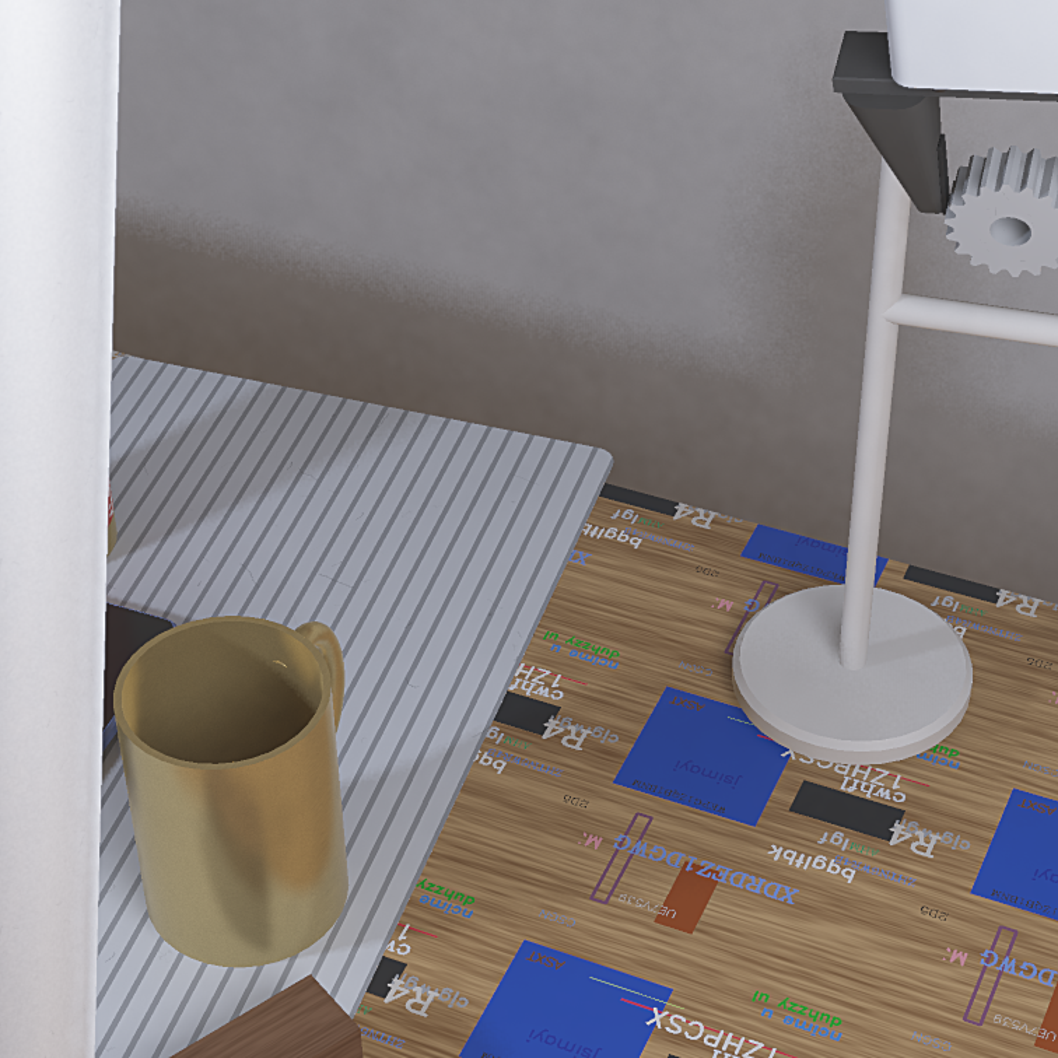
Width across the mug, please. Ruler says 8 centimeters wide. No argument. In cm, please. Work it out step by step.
Physical size = 8.0 cm (your figure)
There's nothing to calculate: the width is 8.0 cm.
